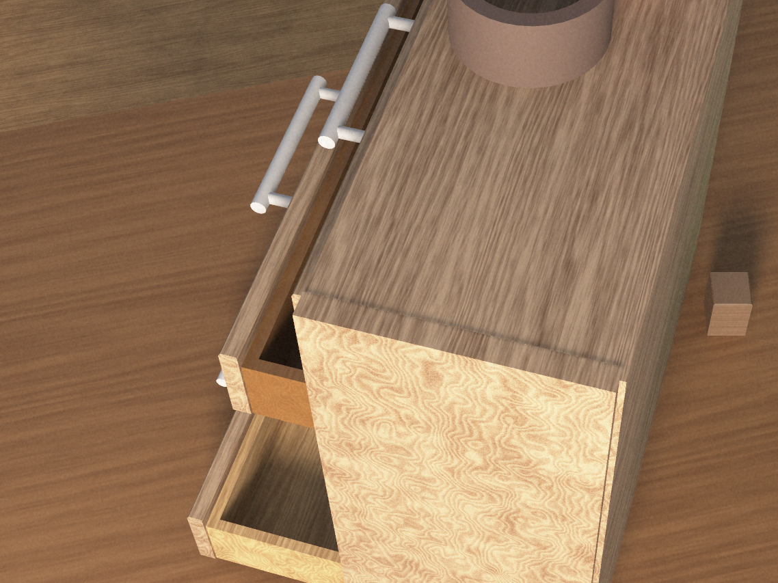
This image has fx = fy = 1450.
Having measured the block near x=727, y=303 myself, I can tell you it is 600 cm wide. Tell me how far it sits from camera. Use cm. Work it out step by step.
600 cm can't be right, so I'll go by the picture.
Physical span ~ 4.1 cm
Opposite edges: (704, 303), (752, 303)
Span in pixels = 752 - 704 = 48 px
Distance = focal length * physical span / span in pixels = 1450 * 4.1 / 48 = 123.9 cm
